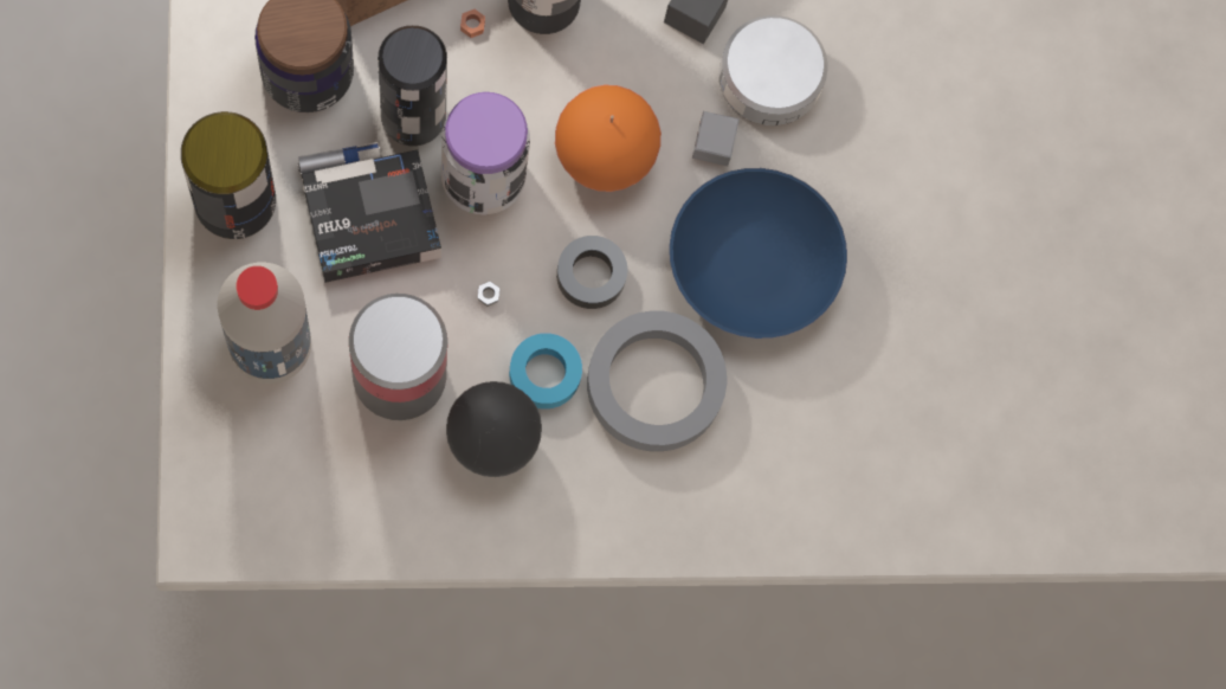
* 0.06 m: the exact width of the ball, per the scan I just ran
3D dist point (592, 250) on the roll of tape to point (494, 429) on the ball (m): 0.16
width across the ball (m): 0.06
